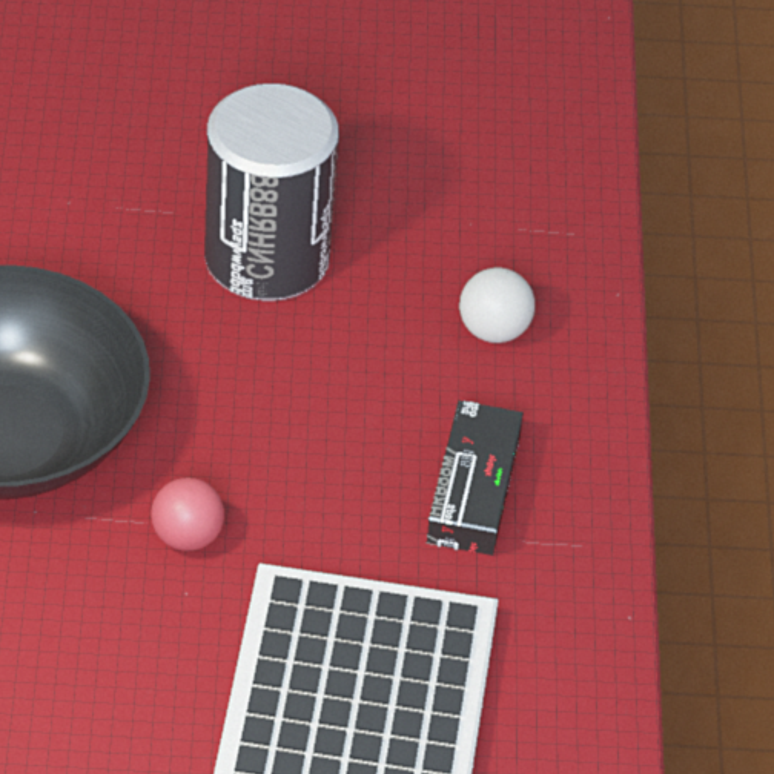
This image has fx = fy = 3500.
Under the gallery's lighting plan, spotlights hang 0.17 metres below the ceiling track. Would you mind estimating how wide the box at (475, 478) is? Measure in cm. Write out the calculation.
Depth: about 192.8 cm
Opposite edges: (441, 470), (509, 485)
Apparent size = sqrt((509 - 441)^2 + (485 - 470)^2) = 70 px
True size = depth * apparent size / focal length = 192.8 * 70 / 3500 = 3.9 cm
